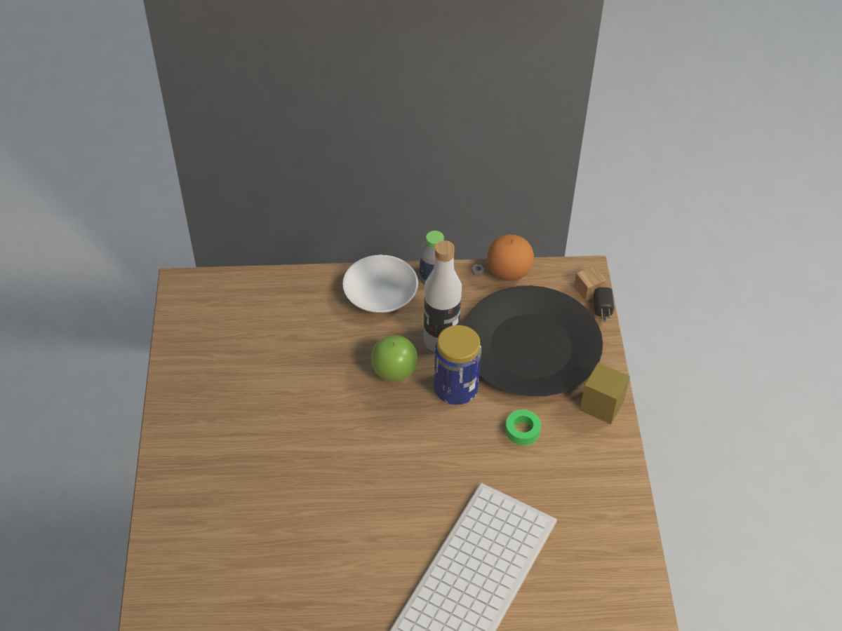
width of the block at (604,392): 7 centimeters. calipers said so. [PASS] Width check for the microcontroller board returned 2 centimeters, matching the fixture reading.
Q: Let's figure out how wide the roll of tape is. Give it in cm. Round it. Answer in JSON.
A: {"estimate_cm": 6}
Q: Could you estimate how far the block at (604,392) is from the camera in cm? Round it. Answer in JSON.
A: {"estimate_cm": 206}
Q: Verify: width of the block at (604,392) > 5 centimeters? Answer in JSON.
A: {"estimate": true}
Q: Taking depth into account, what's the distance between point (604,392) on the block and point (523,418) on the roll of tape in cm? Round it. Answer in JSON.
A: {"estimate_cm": 15}
